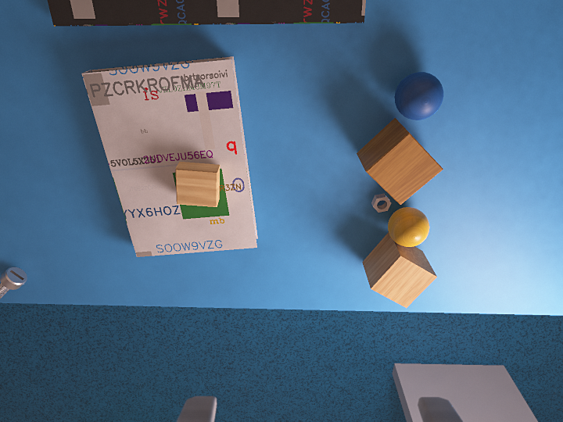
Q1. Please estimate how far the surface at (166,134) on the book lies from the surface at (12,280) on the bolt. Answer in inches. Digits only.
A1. 9.5

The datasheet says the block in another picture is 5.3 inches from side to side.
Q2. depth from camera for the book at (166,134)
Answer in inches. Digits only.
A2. 14.5

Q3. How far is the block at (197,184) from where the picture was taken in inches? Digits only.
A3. 14.6

